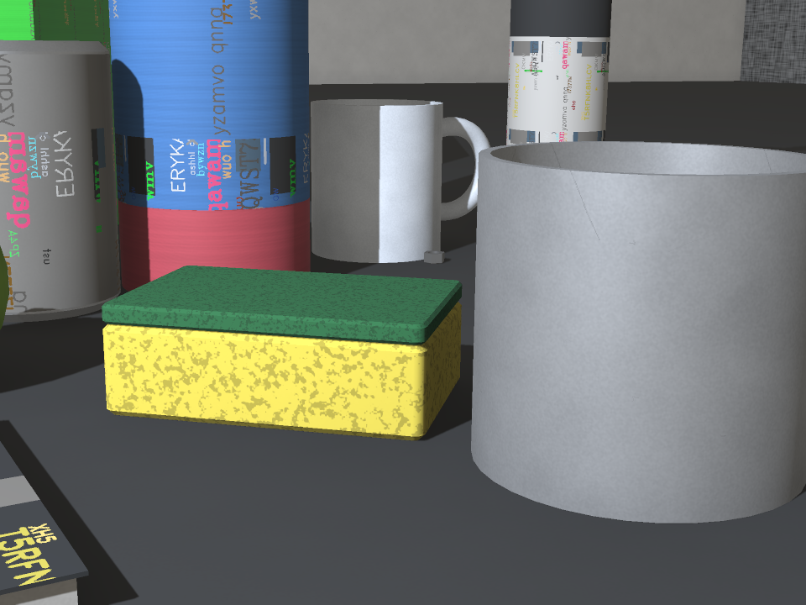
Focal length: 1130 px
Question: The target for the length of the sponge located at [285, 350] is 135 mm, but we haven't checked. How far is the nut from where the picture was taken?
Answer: That's 580 mm.

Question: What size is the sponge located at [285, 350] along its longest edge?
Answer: I'd say 112 mm.

